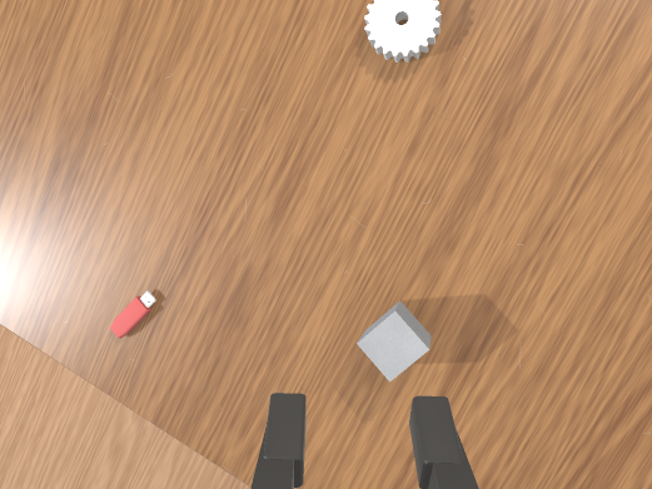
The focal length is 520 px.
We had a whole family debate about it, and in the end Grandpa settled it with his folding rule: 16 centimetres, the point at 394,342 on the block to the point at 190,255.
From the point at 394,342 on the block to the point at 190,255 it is 16 centimetres.
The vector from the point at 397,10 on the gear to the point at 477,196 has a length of 13 centimetres.
